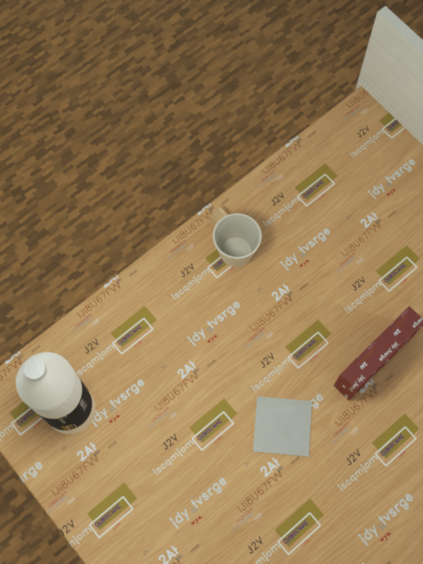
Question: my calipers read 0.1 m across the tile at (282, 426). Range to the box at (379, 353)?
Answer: The camera is separated from the box at (379, 353) by 1.49 m.

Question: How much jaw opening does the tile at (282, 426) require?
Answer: Measured across, the tile at (282, 426) comes to 0.1 m.

